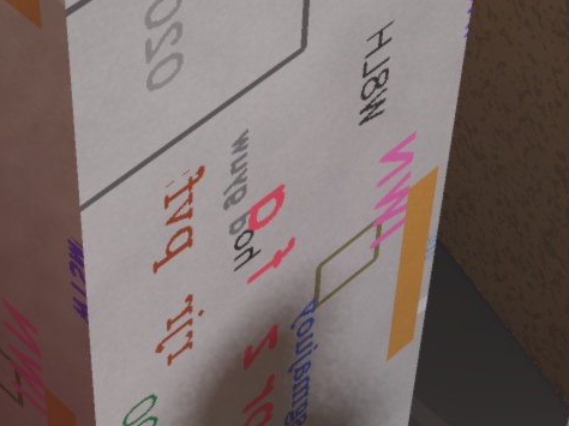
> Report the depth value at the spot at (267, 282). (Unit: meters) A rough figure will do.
0.27 m
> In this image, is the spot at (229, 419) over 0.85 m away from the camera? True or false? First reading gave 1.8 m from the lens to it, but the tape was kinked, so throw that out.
false
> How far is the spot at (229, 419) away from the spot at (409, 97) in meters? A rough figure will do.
0.06 m
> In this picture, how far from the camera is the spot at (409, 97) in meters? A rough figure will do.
0.27 m
